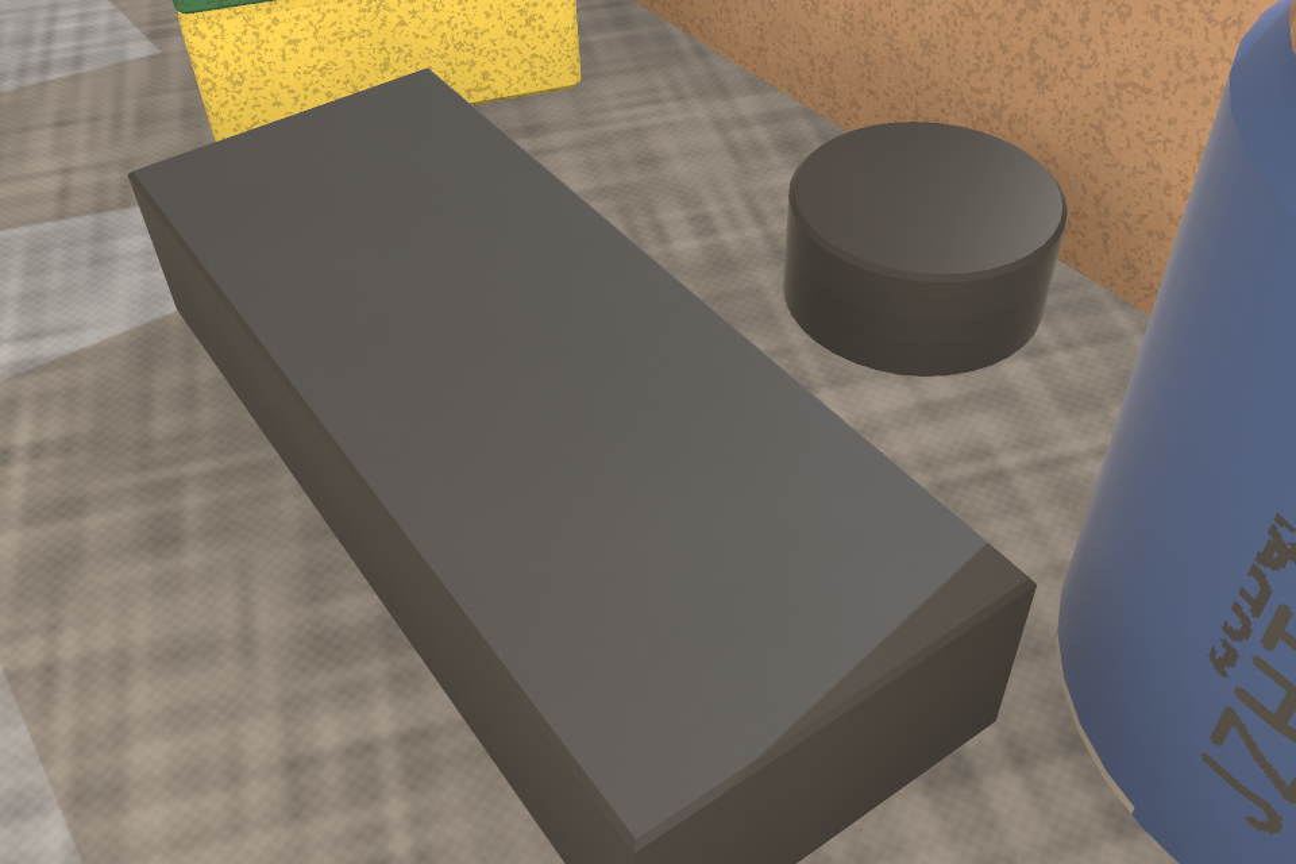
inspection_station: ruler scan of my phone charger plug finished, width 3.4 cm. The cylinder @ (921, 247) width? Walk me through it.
Distance from the camera ~ 23.1 cm
Edges: (786, 238), (1056, 259)
Size in the image = sqrt((1056 - 786)**2 + (259 - 238)**2) = 271 px
Focal length ~ 1290 px
Actual size = distance from the camera * size in the image / focal length = 23.1 * 271 / 1290 = 4.9 cm
